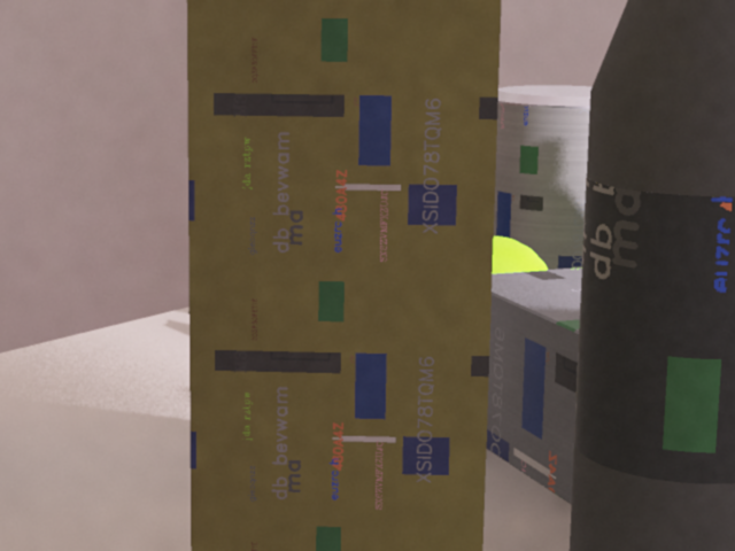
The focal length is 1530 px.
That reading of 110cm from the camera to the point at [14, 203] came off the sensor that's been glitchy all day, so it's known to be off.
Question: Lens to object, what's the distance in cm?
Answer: 404.9cm

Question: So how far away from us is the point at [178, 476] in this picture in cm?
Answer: 51.4cm

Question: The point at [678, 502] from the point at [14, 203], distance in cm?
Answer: 379.9cm

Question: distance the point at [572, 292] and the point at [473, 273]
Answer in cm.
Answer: 20.8cm

